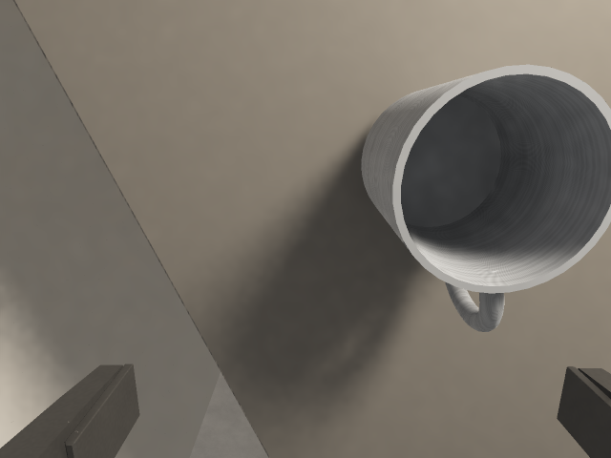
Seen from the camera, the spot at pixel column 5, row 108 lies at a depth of 641 millimetres.
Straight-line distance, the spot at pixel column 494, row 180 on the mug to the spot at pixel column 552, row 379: 153 millimetres.
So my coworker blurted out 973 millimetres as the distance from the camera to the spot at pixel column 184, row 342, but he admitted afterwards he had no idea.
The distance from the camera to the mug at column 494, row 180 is 232 millimetres.
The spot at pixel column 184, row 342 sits 889 millimetres from the camera.
